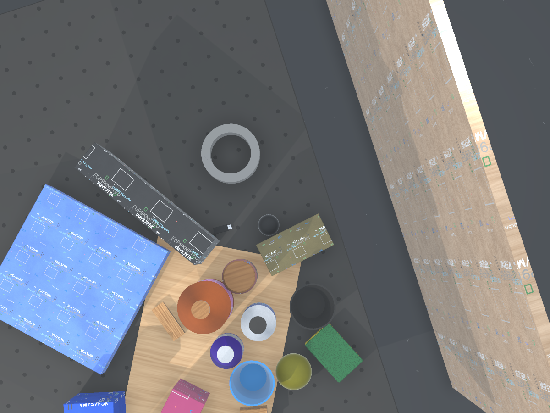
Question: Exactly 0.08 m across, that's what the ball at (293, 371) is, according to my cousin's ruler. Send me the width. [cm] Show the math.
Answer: Real size ≈ 8.0 cm (from the question)
So the width is 8.0 cm.
